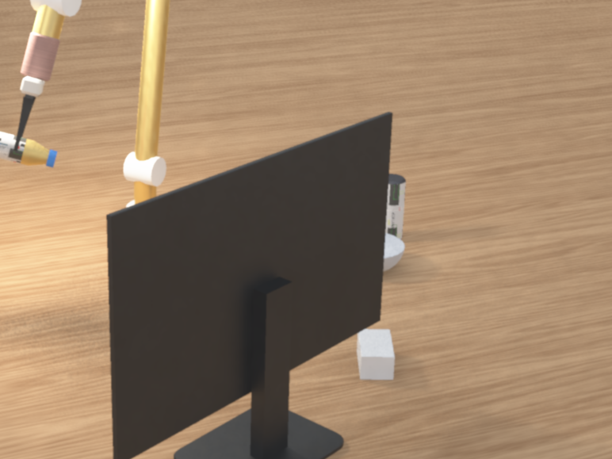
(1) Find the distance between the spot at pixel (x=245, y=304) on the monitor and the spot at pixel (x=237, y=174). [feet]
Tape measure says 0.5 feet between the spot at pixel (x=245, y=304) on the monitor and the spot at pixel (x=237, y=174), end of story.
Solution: 0.5 feet
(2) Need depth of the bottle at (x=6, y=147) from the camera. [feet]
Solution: Around 5.6 feet
